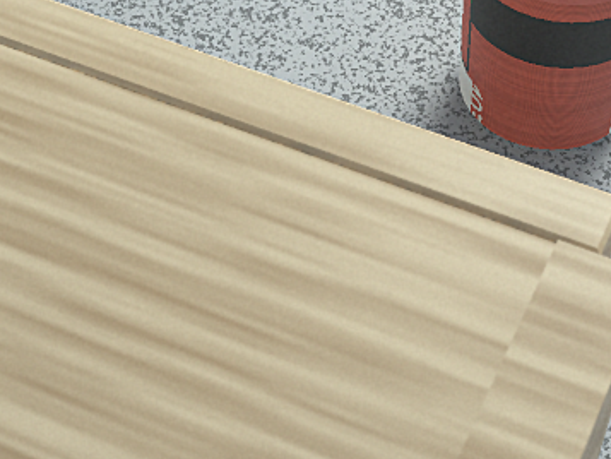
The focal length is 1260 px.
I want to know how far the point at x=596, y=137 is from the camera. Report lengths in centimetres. 48.5 cm.
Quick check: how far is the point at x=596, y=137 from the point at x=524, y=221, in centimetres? 27.7 cm.
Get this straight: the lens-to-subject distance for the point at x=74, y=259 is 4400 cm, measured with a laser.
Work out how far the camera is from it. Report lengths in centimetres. That 4400 cm doesn't fit this picture. I'd estimate 22.2 cm.
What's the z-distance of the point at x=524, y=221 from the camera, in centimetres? 22.1 cm.
